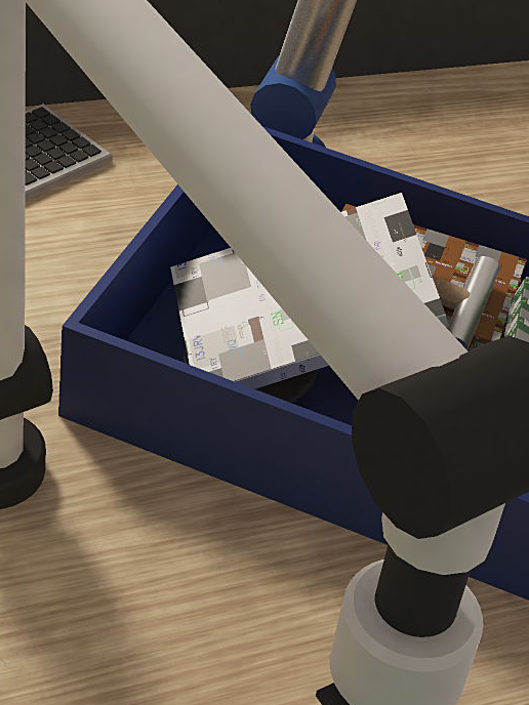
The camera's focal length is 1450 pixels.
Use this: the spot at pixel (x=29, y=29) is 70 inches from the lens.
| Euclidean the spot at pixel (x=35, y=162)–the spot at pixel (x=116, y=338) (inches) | 16.7 |
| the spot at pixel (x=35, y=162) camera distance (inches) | 66.2 |
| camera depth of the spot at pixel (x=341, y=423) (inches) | 50.8 |
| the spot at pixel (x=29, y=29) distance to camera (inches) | 70 |
